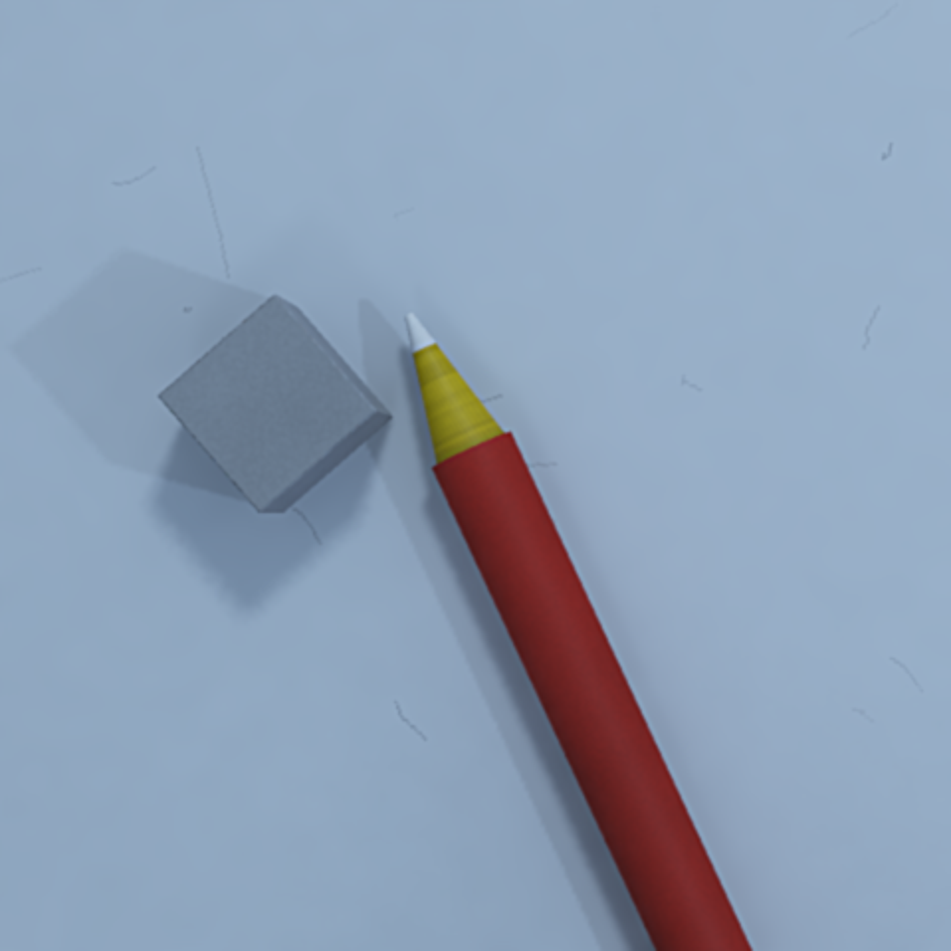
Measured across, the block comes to 0.024 m.
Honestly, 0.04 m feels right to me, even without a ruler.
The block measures 0.024 m across.
